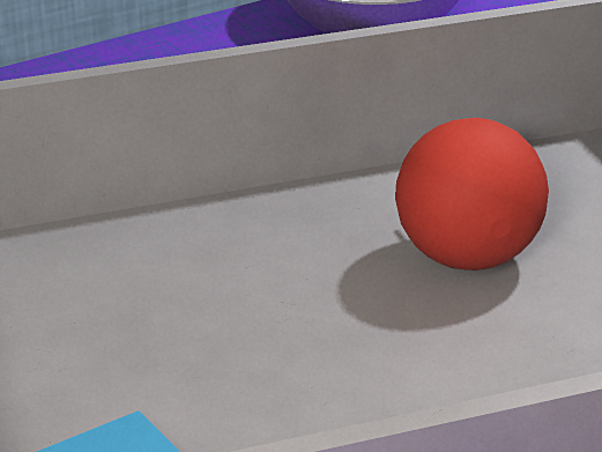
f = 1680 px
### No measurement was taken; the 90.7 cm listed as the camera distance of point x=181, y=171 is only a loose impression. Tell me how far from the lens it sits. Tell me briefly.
Point x=181, y=171 is at a depth of 80.7 cm.

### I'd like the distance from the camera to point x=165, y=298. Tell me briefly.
In camera coordinates, point x=165, y=298 has a depth of 74 cm.

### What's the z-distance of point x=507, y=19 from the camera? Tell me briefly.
Along the camera's viewing axis, point x=507, y=19 is 82.4 cm out.

